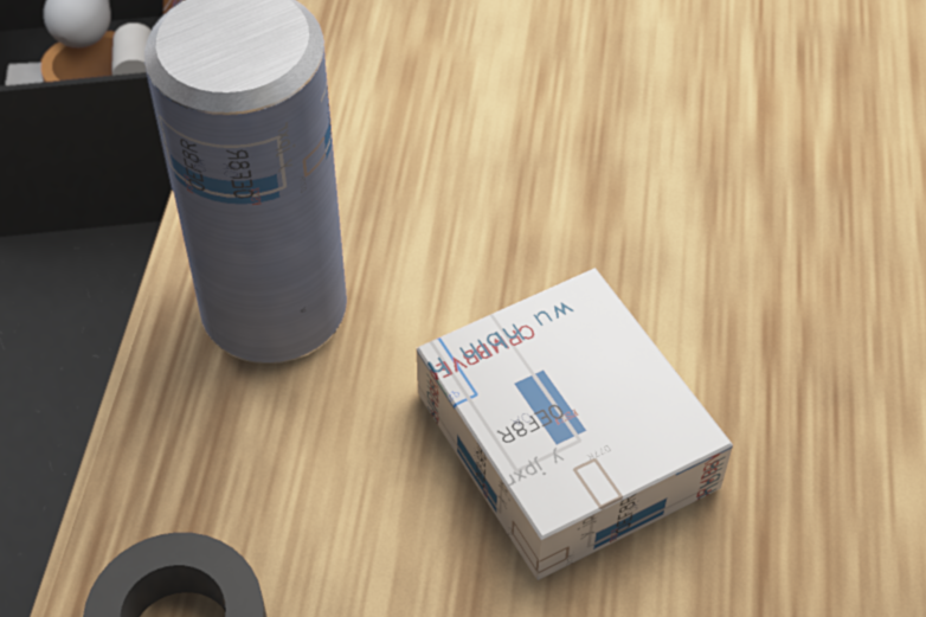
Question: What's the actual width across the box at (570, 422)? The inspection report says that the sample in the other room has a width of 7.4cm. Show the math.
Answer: Distance: about 49.2 cm
Edge pixels: (472, 479), (663, 357)
Size in the image = sqrt((663 - 472)^2 + (479 - 357)^2) = 227 px
Focal length: about 1510 px
True size = distance * size in the image / focal length = 49.2 * 227 / 1510 = 7.4 cm
